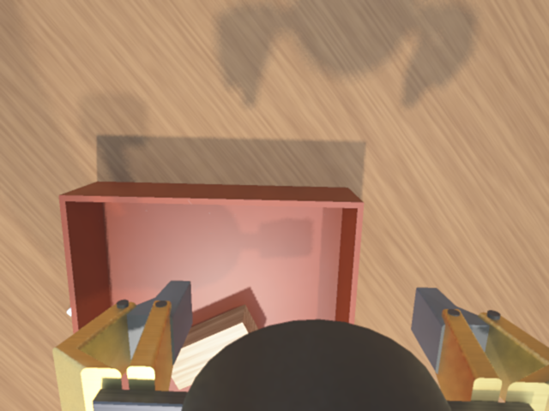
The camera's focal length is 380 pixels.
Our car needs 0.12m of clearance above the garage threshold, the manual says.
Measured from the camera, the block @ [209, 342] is 0.313m away.
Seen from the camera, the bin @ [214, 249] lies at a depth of 0.327m.
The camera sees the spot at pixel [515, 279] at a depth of 0.337m.
